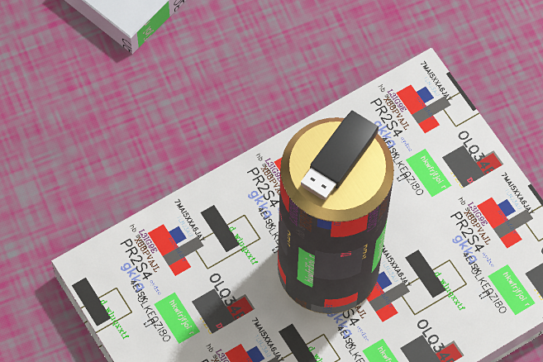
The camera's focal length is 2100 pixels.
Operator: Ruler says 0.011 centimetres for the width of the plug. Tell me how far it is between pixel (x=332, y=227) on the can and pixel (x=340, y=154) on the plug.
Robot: approximately 3.5 centimetres
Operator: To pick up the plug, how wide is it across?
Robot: It looks closer to 1.7 centimetres, so I'd double-check that 0.011 centimetres.
